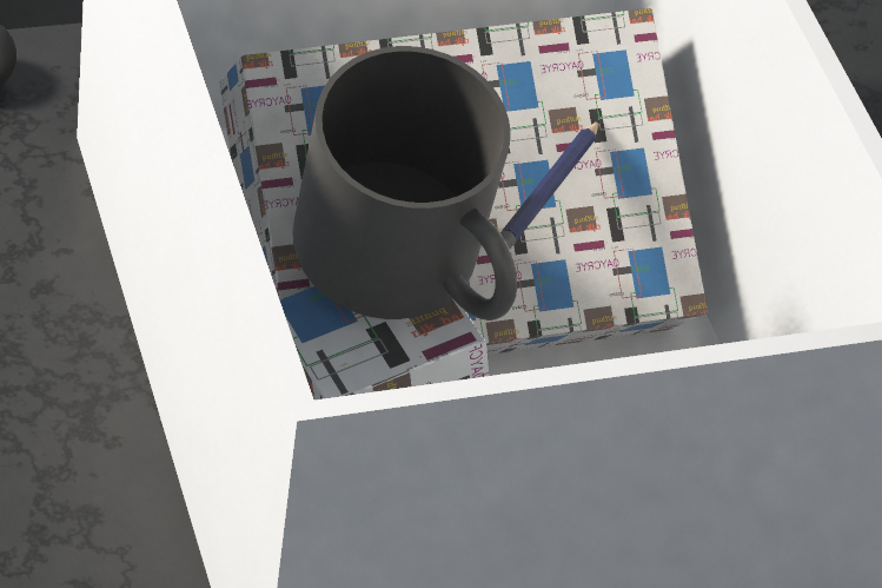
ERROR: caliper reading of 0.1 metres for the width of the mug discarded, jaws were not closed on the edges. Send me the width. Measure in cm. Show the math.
Distance: about 150.1 cm
Edge pixels: (302, 183), (498, 183)
Apparent size = 498 - 302 = 196 px
Focal length: about 3310 px
True size = distance * apparent size / focal length = 150.1 * 196 / 3310 = 8.9 cm
